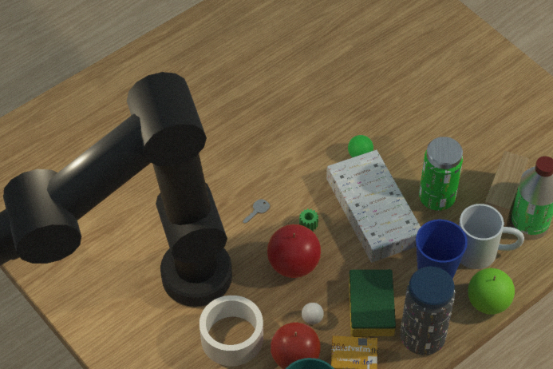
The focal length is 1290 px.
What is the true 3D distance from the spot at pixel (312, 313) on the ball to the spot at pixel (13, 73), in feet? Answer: 5.4
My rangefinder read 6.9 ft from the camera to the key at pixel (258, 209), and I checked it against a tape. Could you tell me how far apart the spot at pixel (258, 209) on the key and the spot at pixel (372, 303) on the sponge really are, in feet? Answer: 0.9
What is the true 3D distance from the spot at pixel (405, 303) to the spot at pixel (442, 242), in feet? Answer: 0.6
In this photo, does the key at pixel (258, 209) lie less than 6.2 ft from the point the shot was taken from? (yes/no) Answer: No
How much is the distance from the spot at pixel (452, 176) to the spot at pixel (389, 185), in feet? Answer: 0.4
